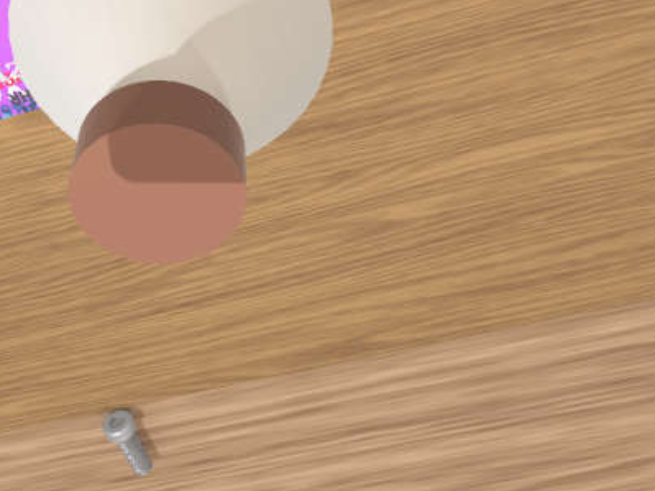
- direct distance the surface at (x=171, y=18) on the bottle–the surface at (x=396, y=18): 7.2 in
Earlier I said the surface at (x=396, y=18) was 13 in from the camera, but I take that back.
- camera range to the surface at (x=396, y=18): 13.3 in
